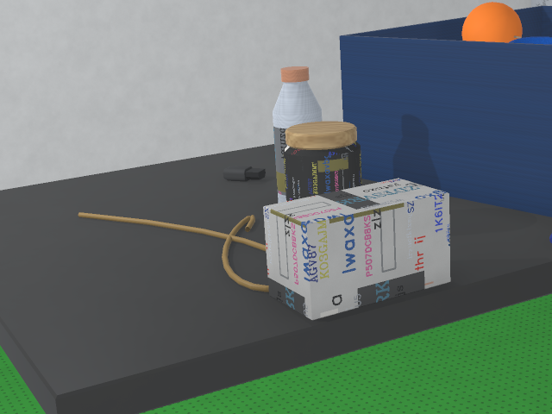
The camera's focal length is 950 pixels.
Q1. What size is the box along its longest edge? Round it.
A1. About 6 in.

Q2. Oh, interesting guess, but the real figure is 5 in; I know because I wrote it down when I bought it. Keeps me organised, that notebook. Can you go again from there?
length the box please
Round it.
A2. 5 in.

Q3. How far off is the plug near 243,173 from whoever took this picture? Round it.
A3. About 38 in.

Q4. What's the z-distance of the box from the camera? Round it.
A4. About 24 in.

